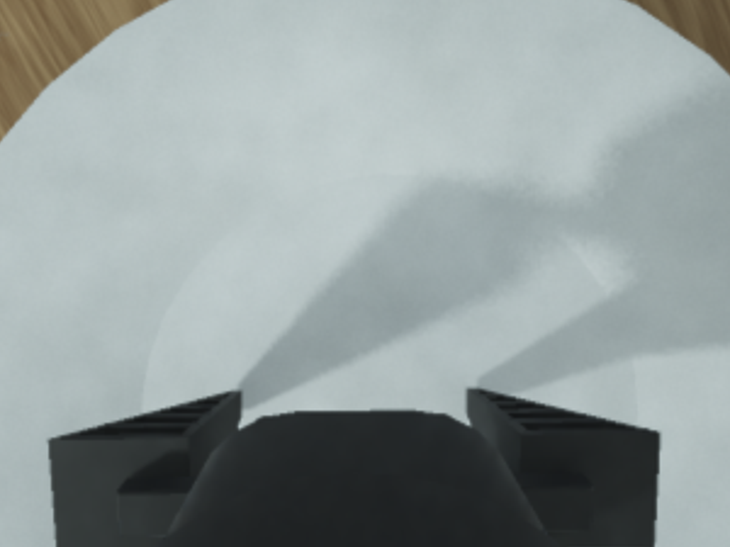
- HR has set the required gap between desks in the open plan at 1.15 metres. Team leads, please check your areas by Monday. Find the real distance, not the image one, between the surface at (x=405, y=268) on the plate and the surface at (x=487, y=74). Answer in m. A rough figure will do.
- 0.06 metres.
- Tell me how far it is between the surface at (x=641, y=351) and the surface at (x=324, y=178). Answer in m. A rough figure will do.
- 0.11 metres.
